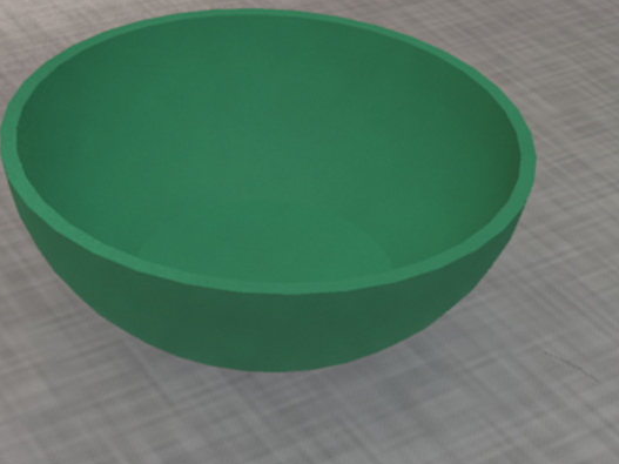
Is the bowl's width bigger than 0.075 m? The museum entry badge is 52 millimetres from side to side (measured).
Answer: Yep
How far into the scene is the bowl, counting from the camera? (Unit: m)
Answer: About 0.326 m
